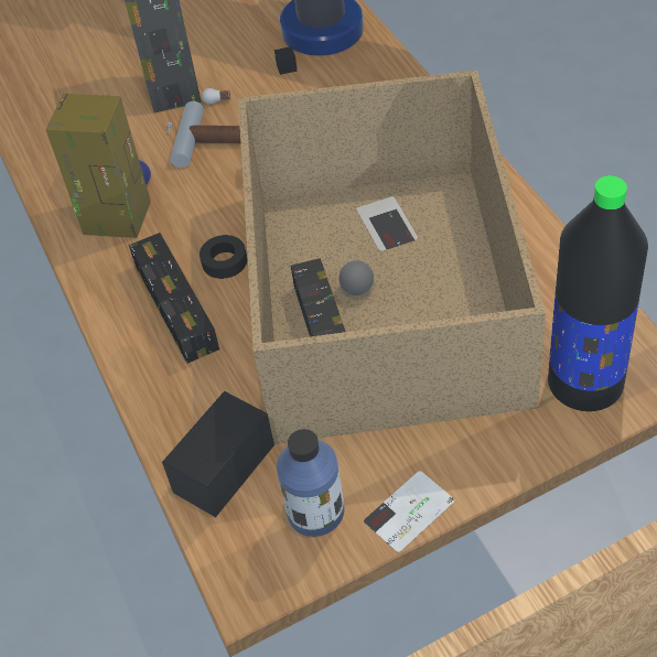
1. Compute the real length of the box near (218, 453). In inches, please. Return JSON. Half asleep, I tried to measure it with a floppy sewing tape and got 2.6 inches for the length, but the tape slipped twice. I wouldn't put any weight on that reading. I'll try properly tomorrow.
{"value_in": 4.8}
